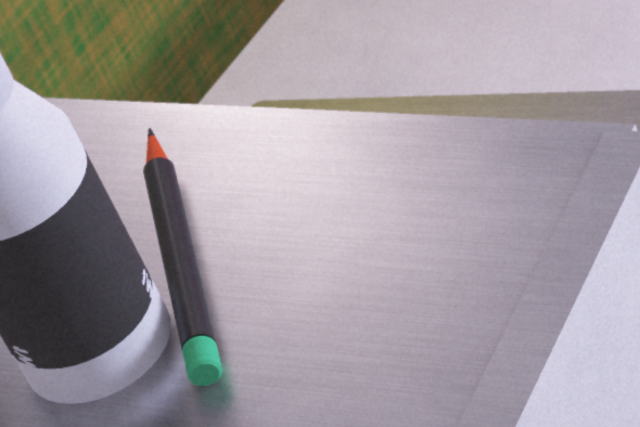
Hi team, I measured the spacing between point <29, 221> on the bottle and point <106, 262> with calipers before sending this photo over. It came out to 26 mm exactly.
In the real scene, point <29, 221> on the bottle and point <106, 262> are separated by 26 mm, point to point.
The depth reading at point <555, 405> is 545 mm.
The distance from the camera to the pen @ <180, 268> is 594 mm.
